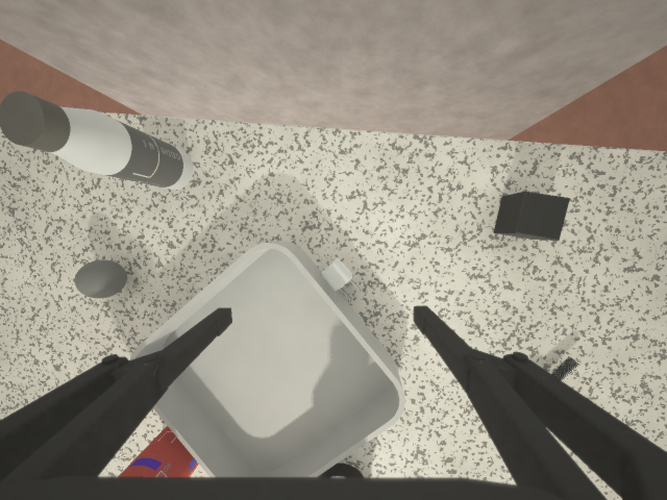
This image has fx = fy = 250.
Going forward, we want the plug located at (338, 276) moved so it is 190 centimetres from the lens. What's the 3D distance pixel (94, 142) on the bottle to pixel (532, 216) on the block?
The distance is about 32.4 centimetres.
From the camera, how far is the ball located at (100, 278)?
That's 24.3 centimetres.
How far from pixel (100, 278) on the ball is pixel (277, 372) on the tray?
approx 19.7 centimetres
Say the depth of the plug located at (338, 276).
23.1 centimetres or so.
